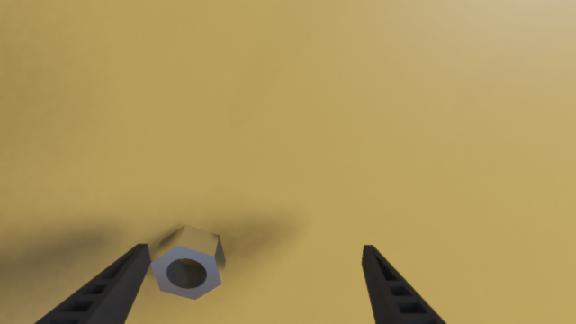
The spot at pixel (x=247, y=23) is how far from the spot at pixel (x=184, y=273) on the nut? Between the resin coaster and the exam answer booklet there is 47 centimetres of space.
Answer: 10.5 centimetres
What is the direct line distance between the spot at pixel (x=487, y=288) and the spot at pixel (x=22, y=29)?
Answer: 21.8 centimetres
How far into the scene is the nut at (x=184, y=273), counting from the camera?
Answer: 14.5 centimetres
